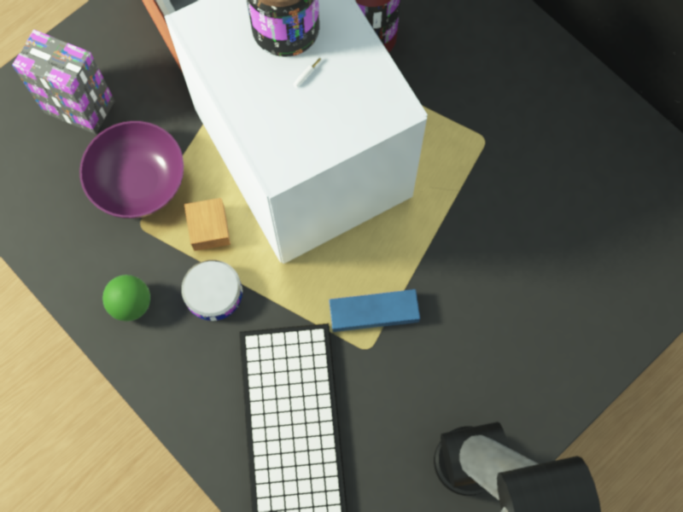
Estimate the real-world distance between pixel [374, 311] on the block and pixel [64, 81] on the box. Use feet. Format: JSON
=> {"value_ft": 2}
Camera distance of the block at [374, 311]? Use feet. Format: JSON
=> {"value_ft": 5}
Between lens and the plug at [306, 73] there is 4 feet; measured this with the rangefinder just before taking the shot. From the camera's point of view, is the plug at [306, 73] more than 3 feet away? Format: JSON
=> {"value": true}
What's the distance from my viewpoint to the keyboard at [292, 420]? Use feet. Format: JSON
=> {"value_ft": 4}
